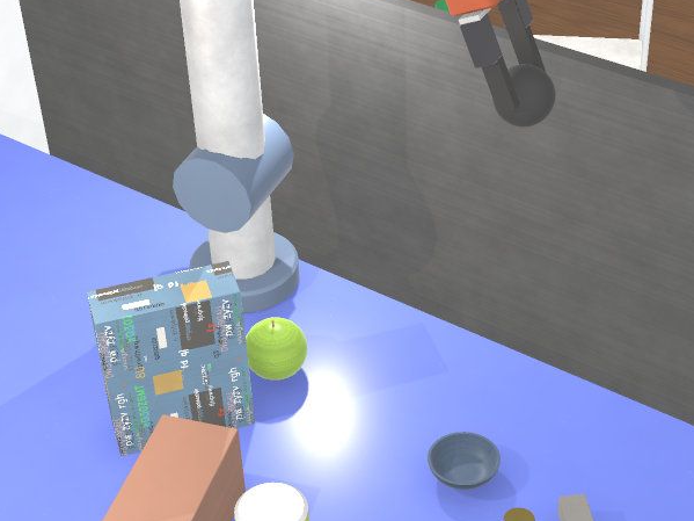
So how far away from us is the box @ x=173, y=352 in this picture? roughly 1.61 m
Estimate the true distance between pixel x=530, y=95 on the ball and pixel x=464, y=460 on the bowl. roughly 0.42 m
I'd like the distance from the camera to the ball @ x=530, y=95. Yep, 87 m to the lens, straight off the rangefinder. 87 m can't be right. It looks like about 1.53 m.
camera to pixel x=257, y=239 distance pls roughly 1.83 m
